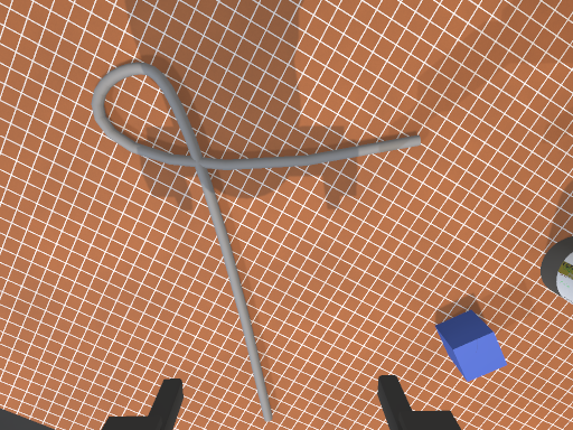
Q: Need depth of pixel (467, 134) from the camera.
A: 22.3 cm
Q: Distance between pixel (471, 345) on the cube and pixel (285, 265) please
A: 12.8 cm
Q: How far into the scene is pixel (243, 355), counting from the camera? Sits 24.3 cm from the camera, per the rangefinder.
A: 24.3 cm
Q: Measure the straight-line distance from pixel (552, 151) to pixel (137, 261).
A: 25.7 cm
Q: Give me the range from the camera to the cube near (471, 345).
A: 21.5 cm
